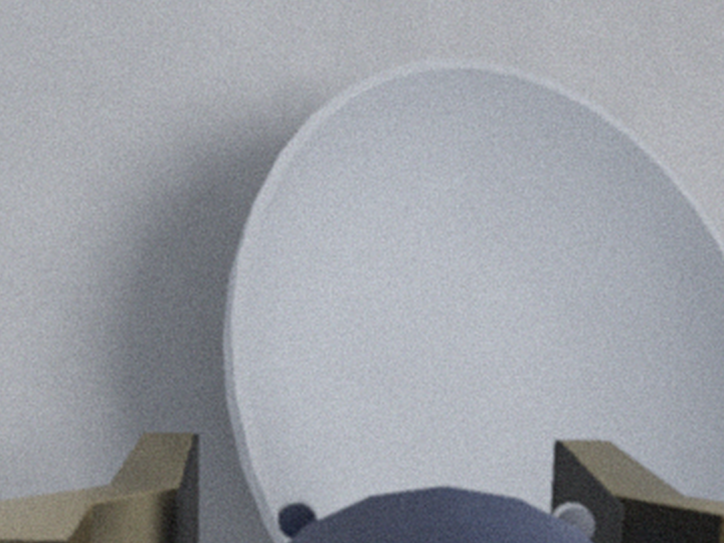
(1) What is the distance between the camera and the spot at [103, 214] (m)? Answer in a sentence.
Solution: The range from the camera to the spot at [103, 214] is 0.241 meters.
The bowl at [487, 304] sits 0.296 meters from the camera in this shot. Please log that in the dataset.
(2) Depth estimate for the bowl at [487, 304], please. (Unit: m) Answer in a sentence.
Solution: The bowl at [487, 304] is at a depth of 0.296 meters.
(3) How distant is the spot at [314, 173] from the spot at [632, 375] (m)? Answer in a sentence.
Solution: A string stretched from the spot at [632, 375] to the spot at [314, 173] would measure 0.13 meters.
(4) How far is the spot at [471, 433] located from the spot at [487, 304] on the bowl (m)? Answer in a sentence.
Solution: Measured in 3D, the distance from the spot at [487, 304] on the bowl to the spot at [471, 433] is 0.045 meters.
